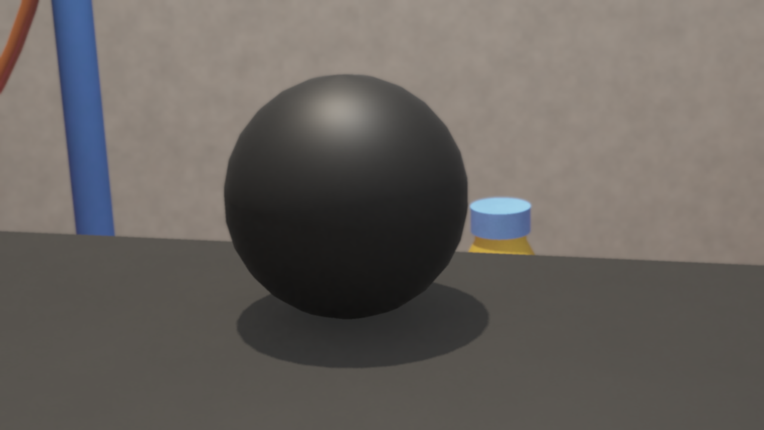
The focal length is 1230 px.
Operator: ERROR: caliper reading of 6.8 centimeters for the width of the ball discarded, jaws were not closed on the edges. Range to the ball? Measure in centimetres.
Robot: 30.5
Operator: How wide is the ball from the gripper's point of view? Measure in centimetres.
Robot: 6.4
